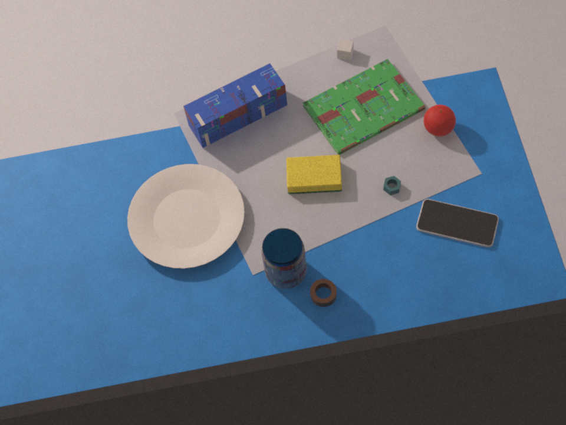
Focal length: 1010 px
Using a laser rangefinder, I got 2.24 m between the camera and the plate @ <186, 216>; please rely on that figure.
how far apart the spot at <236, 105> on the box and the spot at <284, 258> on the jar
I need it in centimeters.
42
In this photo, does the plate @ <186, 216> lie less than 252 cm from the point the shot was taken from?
yes
